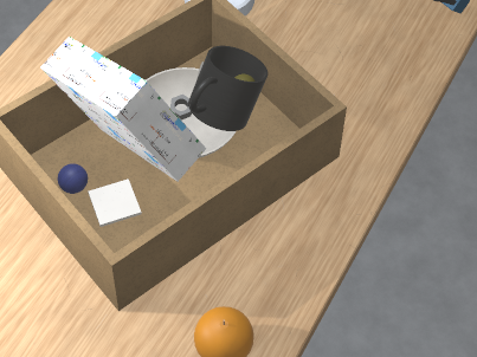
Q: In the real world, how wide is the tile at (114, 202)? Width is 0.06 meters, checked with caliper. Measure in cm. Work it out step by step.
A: Physical size ≈ 6.0 cm (from the question)
Answer: 6.0 cm
